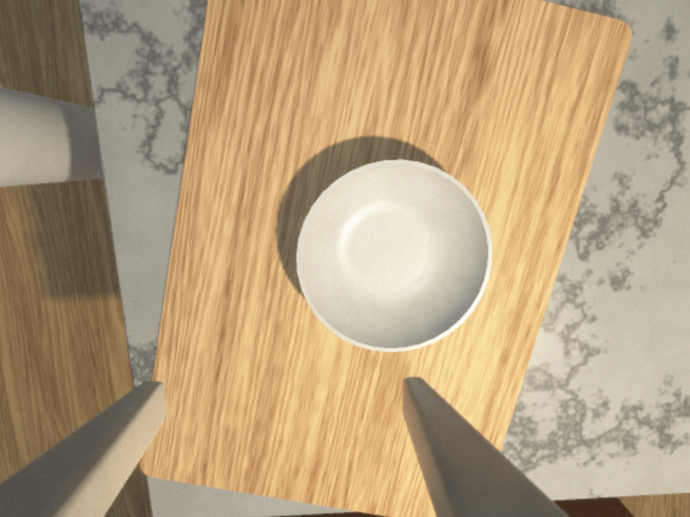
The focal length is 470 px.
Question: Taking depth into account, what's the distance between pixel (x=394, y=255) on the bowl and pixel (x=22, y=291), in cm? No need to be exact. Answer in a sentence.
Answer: Measured in 3D, the distance from pixel (x=394, y=255) on the bowl to pixel (x=22, y=291) is 94 centimeters.

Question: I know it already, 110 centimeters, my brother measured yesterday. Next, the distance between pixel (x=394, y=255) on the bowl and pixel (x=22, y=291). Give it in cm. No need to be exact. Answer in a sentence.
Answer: Measured in 3D, the distance from pixel (x=394, y=255) on the bowl to pixel (x=22, y=291) is 110 centimeters.

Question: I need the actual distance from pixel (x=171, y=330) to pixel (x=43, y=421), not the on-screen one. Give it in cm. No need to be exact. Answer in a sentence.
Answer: From pixel (x=171, y=330) to pixel (x=43, y=421) it is 105 centimeters.

